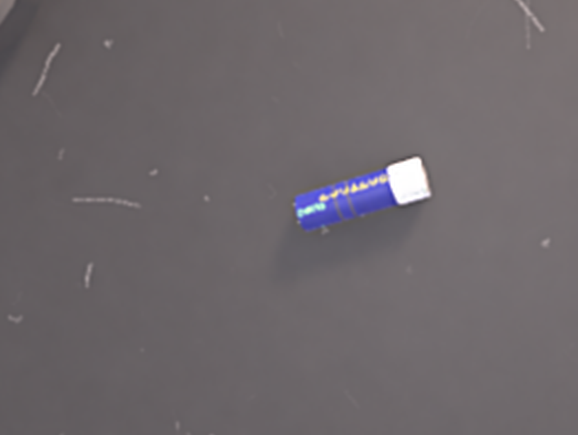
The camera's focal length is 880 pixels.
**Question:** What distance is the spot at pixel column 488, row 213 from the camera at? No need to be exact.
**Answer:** 13 inches

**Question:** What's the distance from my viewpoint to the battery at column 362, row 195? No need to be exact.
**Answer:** 13 inches

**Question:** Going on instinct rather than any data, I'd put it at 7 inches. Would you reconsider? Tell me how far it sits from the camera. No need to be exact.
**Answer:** 13 inches

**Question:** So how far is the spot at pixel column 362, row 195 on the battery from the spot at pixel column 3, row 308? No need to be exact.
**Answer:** 7 inches

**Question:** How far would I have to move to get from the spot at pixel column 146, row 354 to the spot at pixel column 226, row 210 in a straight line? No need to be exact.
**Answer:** 3 inches

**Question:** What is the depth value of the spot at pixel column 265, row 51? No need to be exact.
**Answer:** 14 inches

